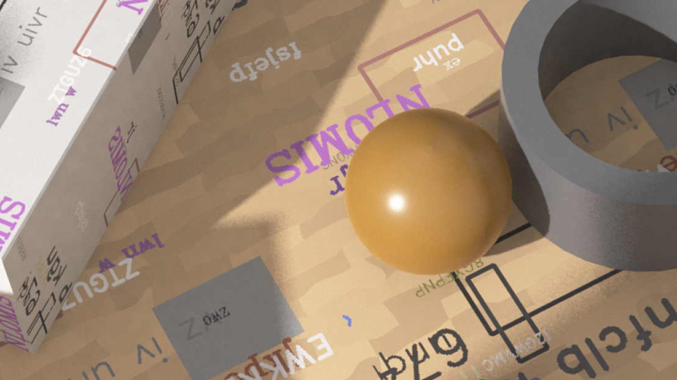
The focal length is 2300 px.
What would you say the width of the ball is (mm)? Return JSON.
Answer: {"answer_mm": 55}
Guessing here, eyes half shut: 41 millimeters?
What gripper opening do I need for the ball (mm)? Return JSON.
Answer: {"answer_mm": 55}
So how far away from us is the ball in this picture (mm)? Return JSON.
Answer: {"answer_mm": 749}
